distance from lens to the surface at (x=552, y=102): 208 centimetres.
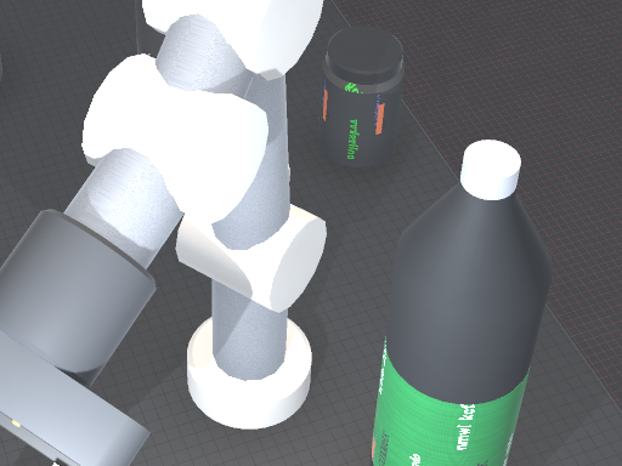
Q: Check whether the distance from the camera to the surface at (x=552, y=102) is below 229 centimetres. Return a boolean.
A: True
